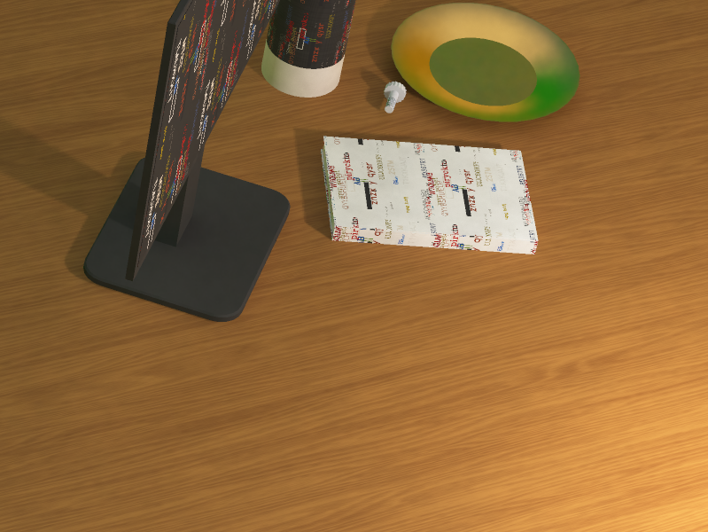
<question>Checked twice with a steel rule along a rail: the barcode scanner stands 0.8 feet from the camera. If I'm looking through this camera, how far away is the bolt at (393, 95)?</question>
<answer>Its depth is about 12.7 feet.</answer>
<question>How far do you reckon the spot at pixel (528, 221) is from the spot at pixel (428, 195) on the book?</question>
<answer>About 0.4 feet apart.</answer>
